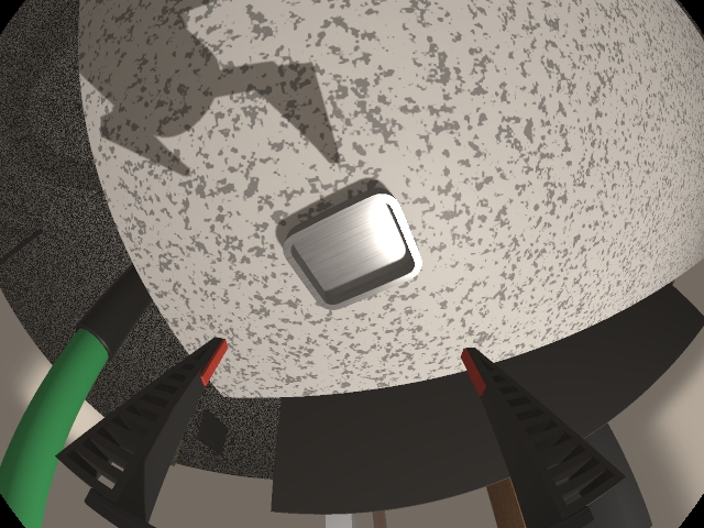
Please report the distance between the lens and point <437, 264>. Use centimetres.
24.6 cm
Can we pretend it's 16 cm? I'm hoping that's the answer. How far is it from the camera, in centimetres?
24.6 cm
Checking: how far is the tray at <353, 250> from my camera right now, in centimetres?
22.9 cm
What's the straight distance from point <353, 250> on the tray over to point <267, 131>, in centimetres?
12.3 cm
